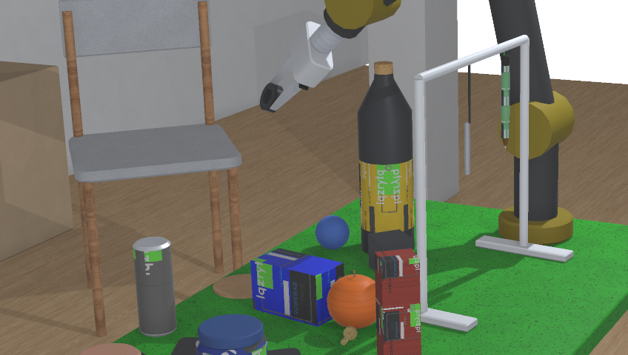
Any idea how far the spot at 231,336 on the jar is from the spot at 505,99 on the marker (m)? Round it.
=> 0.7m
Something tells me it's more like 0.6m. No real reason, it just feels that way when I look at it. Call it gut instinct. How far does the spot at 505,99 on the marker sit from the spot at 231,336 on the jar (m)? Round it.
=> 0.7m
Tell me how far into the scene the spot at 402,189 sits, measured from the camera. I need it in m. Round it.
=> 2.1m
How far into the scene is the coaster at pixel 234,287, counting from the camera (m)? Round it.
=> 2m
